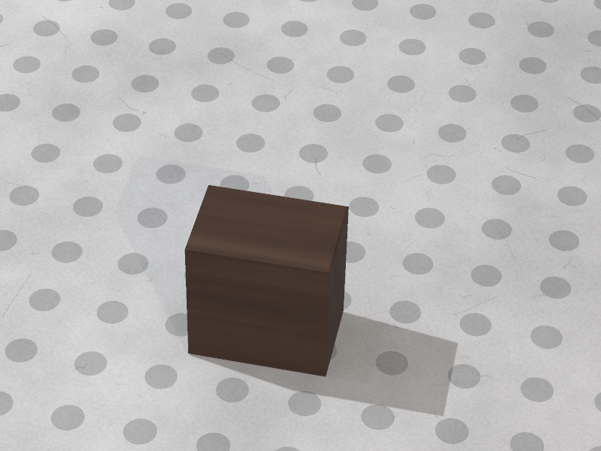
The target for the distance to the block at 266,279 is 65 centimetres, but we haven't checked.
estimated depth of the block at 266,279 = 52 centimetres
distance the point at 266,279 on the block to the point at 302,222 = 2 centimetres
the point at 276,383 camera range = 54 centimetres
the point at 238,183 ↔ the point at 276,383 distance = 9 centimetres
